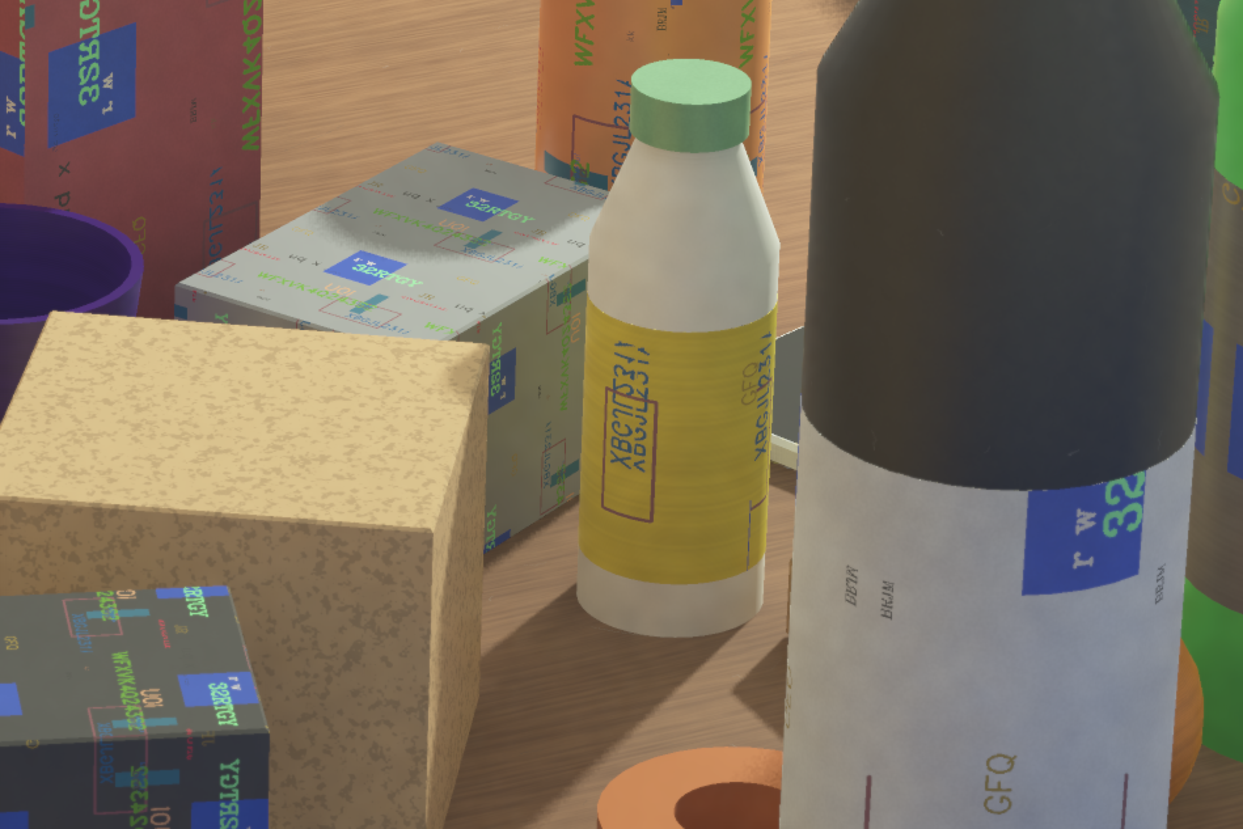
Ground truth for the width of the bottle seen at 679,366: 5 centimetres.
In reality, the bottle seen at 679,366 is 5 centimetres wide.
